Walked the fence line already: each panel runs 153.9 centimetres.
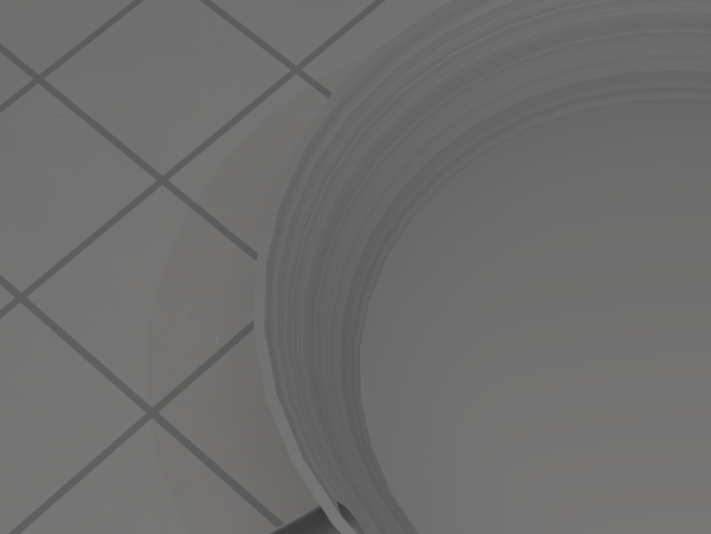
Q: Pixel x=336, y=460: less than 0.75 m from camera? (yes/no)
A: Yes
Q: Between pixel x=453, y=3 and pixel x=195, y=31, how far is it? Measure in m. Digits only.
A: 0.098
